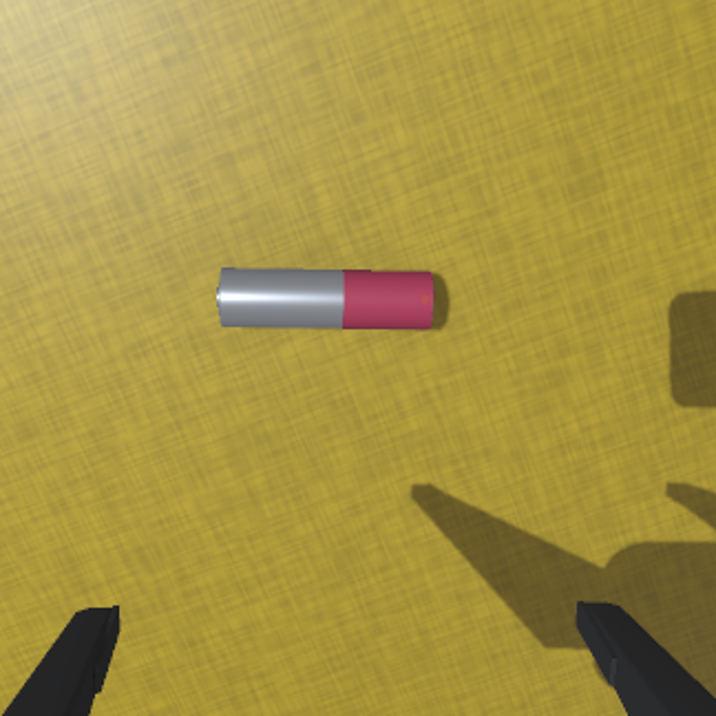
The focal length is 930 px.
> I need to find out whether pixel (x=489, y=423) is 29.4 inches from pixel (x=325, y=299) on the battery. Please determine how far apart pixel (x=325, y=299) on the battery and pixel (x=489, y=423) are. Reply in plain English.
Close to 2.9 inches.
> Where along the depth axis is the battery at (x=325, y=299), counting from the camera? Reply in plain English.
11 inches or so.
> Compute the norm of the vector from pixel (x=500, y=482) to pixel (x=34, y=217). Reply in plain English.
approx 6.9 inches
